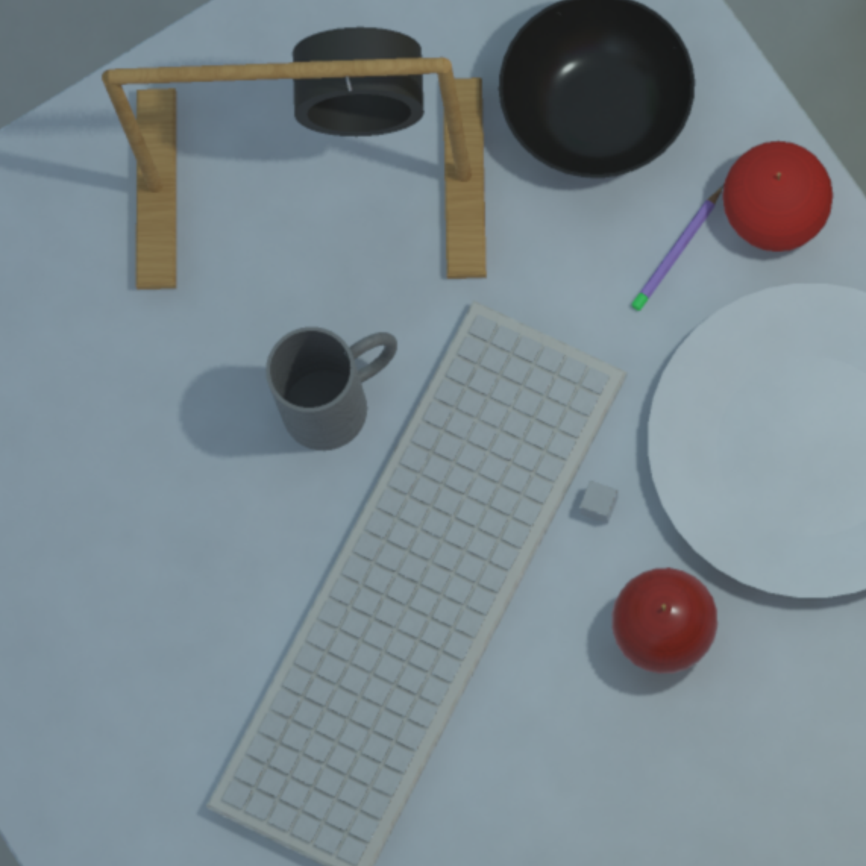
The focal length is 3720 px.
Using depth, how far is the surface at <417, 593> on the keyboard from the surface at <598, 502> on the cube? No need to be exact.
about 15cm
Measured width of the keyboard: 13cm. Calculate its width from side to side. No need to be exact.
13cm
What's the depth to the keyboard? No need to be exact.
about 279cm
